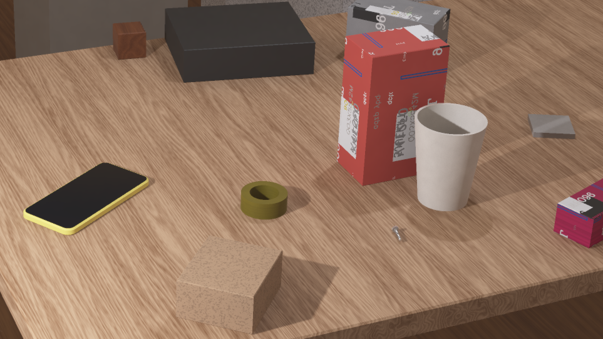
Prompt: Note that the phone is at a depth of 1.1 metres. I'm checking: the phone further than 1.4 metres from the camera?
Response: no

